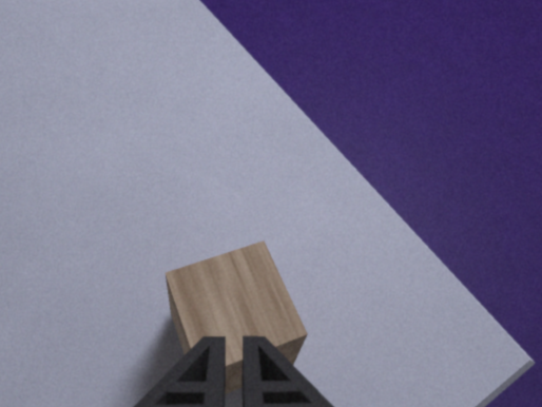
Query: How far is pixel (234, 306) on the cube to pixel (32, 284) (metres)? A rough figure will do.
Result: 0.08
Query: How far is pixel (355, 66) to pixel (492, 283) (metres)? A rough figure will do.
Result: 0.7
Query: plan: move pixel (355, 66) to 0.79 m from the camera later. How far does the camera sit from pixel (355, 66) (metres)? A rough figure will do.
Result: 1.53
